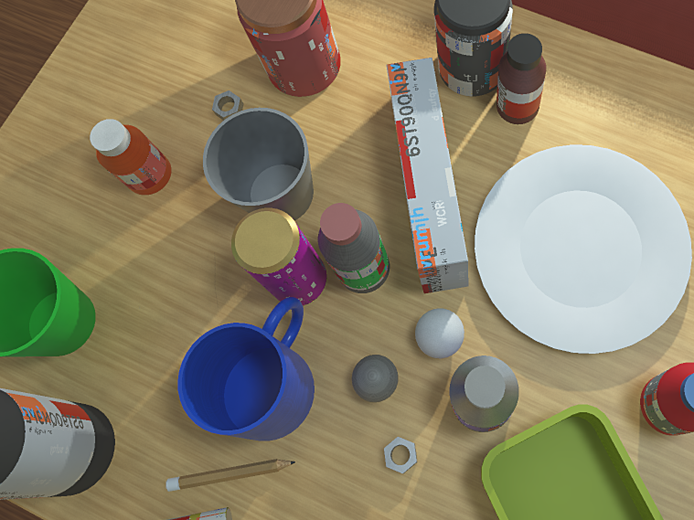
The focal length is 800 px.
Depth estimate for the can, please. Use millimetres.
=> 612 millimeters
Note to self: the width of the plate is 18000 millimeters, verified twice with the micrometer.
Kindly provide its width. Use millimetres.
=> 18000 millimeters can't be right. It looks like about 195 millimeters.
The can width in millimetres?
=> 49 millimeters
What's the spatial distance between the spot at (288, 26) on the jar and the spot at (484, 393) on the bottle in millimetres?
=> 344 millimeters
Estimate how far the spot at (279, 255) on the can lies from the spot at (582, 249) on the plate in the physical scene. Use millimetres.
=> 284 millimeters
